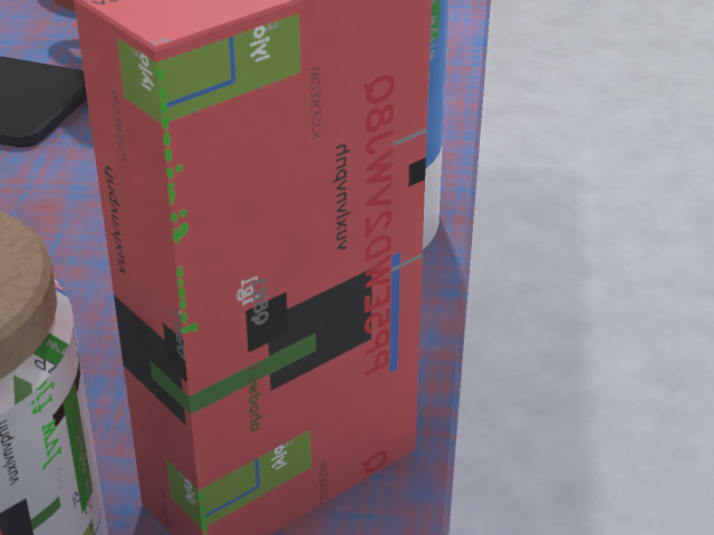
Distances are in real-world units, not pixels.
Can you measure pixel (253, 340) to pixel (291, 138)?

The distance is about 2.5 in.

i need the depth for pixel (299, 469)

It's 16.4 in away.

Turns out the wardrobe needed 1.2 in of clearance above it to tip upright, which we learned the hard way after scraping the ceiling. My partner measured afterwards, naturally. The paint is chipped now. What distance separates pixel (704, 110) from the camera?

The depth is 93.5 in.

